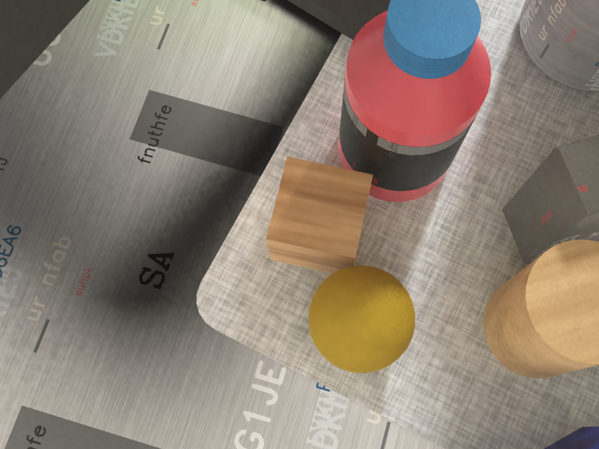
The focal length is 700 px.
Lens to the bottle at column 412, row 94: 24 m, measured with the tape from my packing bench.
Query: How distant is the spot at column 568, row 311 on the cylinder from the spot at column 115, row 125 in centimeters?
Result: 21.5 cm.
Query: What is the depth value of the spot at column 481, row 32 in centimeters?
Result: 34.3 cm.
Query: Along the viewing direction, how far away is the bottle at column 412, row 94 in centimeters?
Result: 24 m can't be right. It looks like about 23.7 cm.
